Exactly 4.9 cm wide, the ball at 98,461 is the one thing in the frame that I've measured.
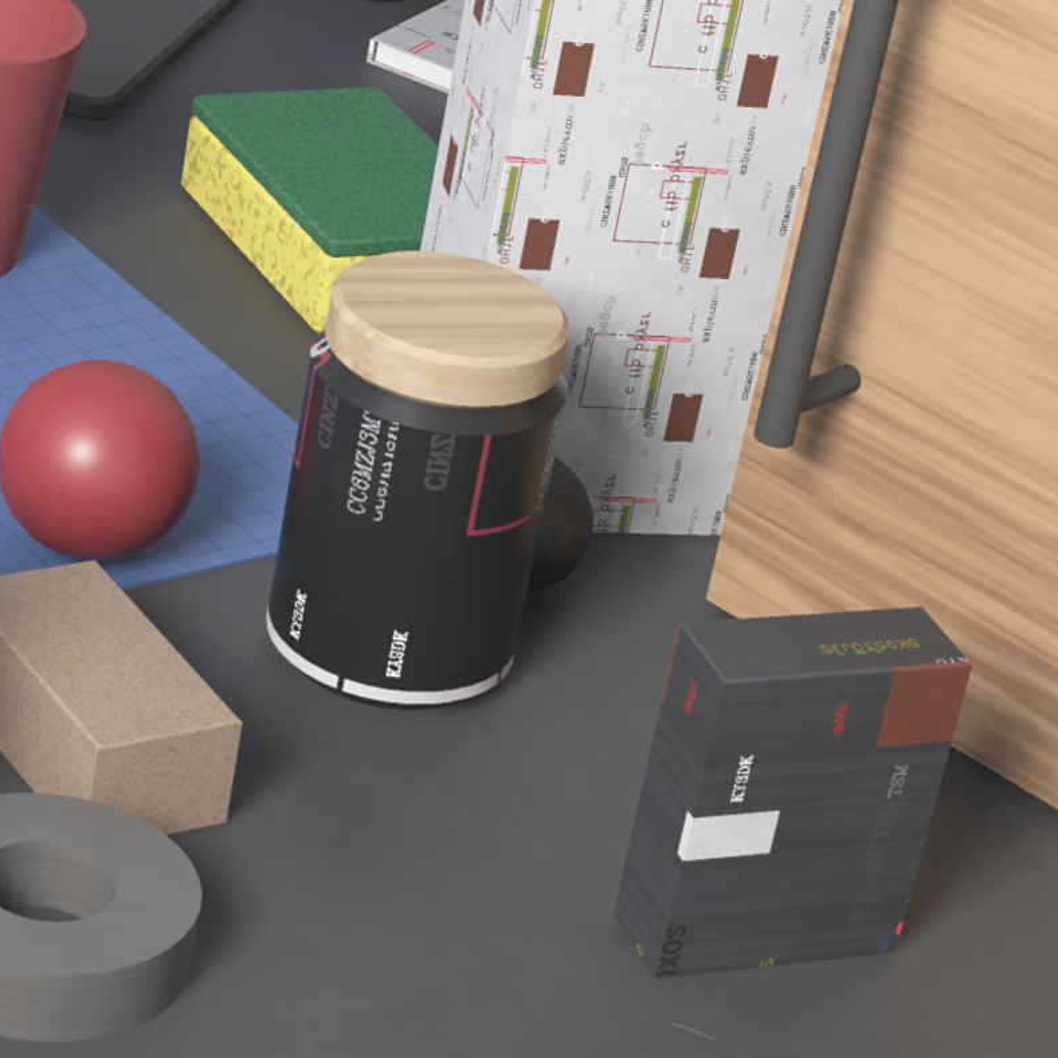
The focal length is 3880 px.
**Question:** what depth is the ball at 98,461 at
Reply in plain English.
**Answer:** The distance from the camera to the ball at 98,461 is 94.3 cm.

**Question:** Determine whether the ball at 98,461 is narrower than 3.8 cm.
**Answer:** No.

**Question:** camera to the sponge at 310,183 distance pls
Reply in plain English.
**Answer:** Measured from the camera, the sponge at 310,183 is 112.2 cm away.

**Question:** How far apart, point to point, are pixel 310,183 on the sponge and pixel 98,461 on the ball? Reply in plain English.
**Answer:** Pixel 310,183 on the sponge and pixel 98,461 on the ball are 20.1 cm apart.

